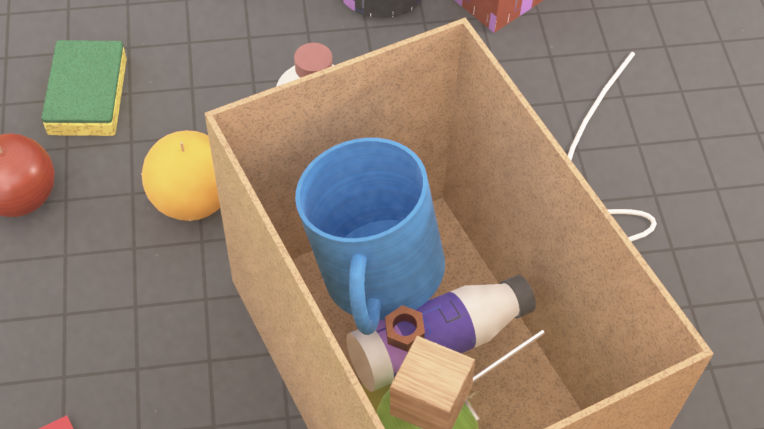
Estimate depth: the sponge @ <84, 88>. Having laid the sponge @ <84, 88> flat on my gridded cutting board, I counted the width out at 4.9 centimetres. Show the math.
Real span ≈ 4.9 cm (your figure)
Edges: (48, 82), (120, 93)
Span in the image = √((120 − 48)² + (93 − 82)²) = 73 px
Focal length ≈ 1140 px
Depth = focal length × real span / span in the image = 1140 × 4.9 / 73 = 76.5 cm
